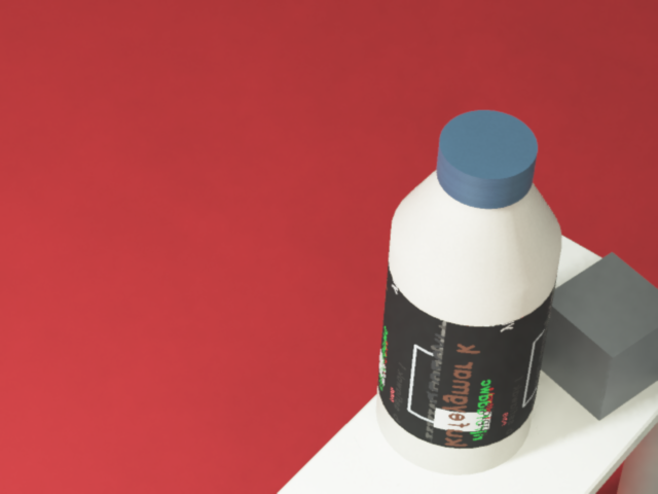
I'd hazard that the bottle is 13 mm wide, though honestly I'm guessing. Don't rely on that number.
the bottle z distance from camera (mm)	648
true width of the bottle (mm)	53
